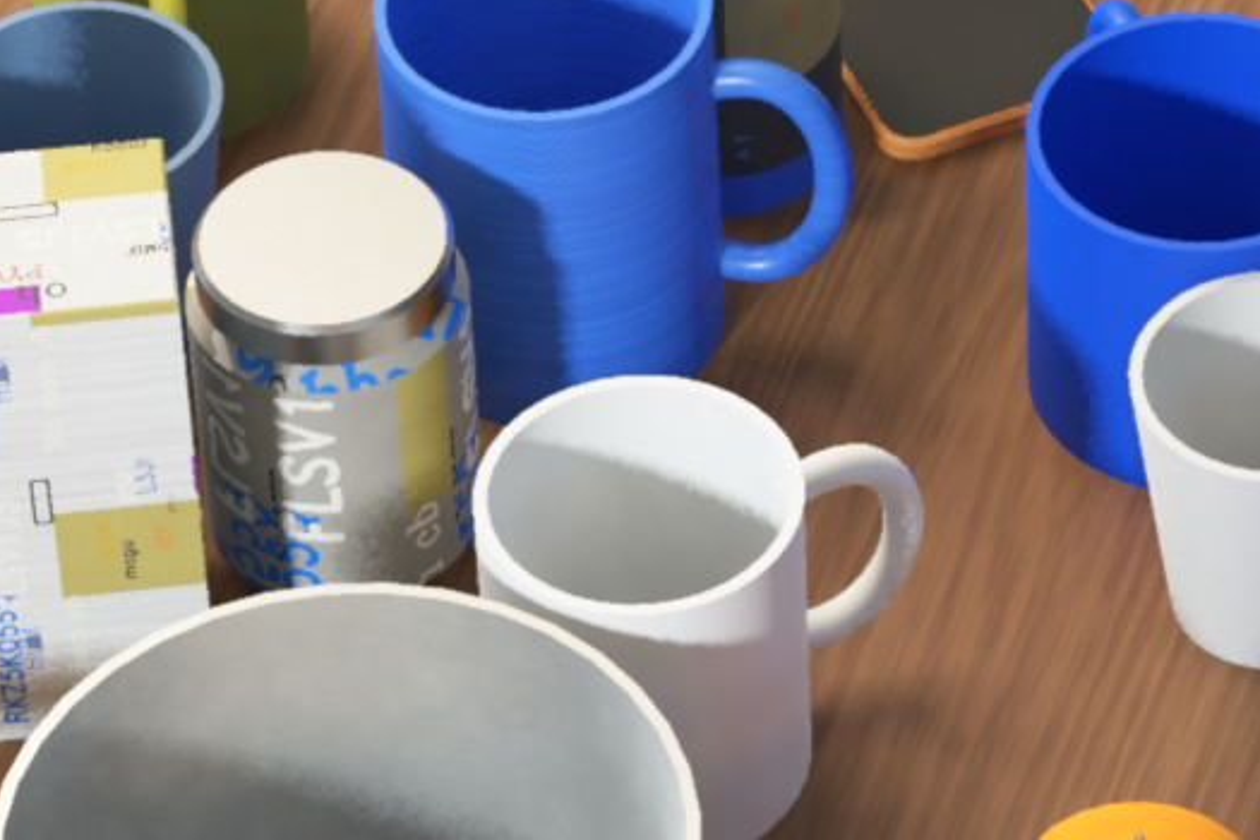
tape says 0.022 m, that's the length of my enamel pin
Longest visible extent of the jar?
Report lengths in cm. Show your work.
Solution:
Depth ~ 215.2 cm
Edge pixels: (318, 155), (346, 581)
Span in pixels = sqrt((346 - 318)**2 + (581 - 155)**2) = 427 px
Focal length ~ 8340 px
True span = depth * span in pixels / focal length = 215.2 * 427 / 8340 = 11.0 cm
